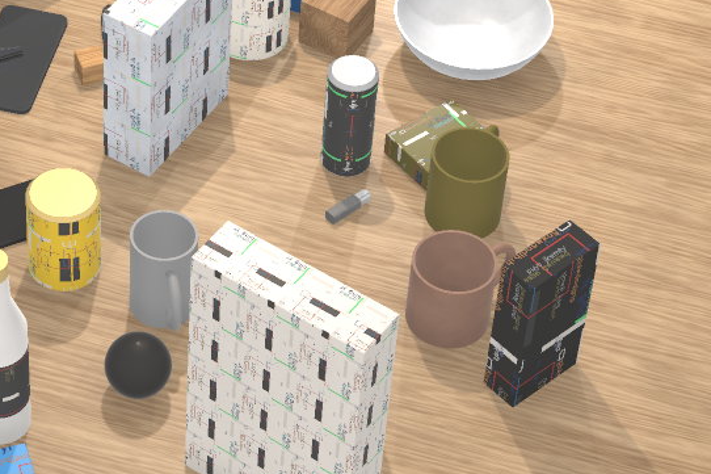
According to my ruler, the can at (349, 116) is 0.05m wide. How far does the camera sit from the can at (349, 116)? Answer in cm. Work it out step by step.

Physical span = 5.0 cm (your figure)
Edge pixels: (325, 114), (374, 118)
Span in pixels = √((374 − 325)² + (118 − 114)²) = 49 px
Focal length ≈ 2610 px
Distance from the camera = focal length × physical span ÷ span in pixels = 2610 × 5.0 ÷ 49 = 266.3 cm
